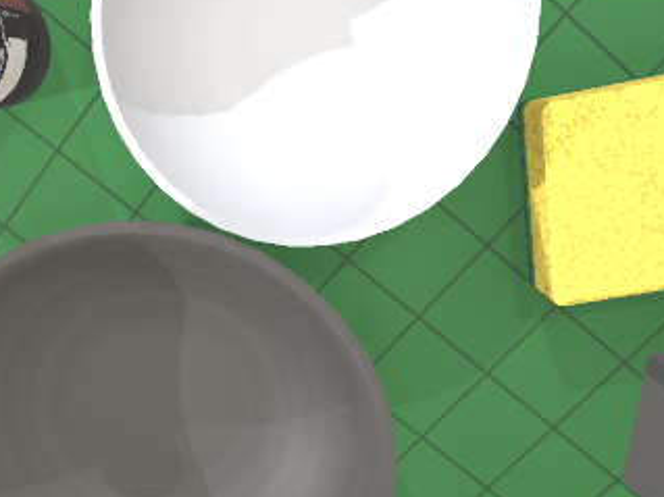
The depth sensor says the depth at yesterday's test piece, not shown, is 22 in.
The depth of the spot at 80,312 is 11 in.
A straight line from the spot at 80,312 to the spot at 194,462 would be 3 in long.
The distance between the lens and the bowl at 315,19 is 10 in.
